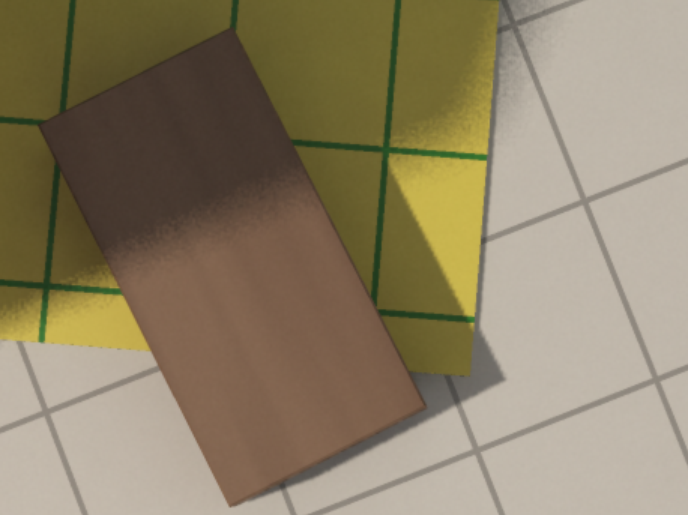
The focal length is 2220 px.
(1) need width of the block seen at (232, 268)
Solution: 1.1 inches
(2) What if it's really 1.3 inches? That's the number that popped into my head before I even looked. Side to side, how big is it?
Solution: 1.1 inches
